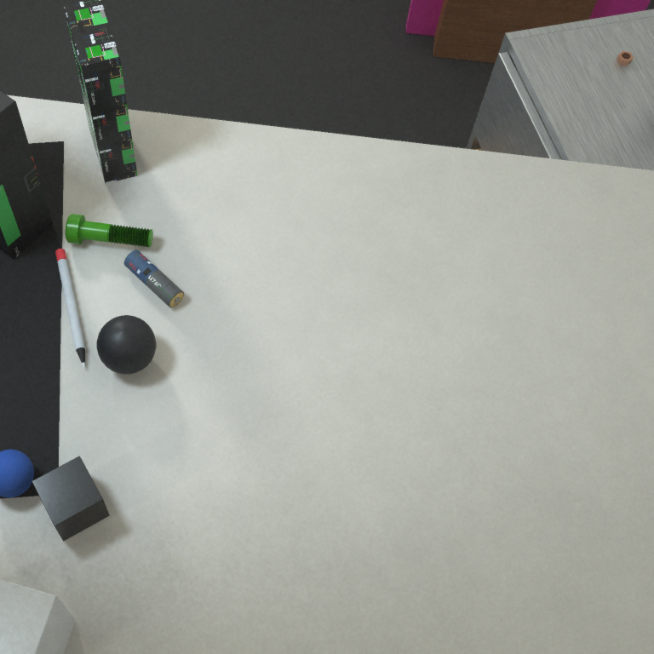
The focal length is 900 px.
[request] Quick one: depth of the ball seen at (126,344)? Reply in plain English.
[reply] Estimated at 838 millimetres.
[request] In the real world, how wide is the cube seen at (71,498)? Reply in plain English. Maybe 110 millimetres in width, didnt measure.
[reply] I'd put it at 46 millimetres.
